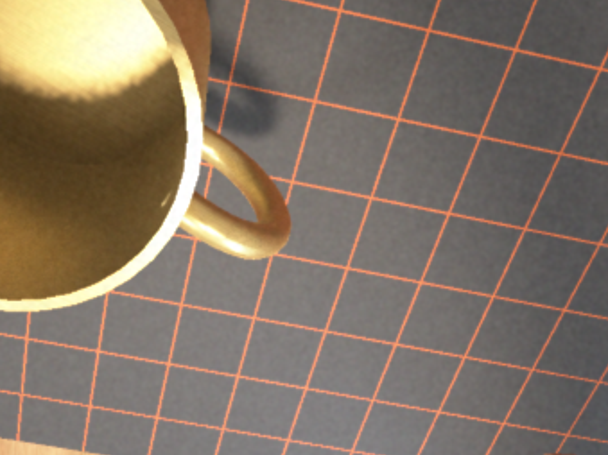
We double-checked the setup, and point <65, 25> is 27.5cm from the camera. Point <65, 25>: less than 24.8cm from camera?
no

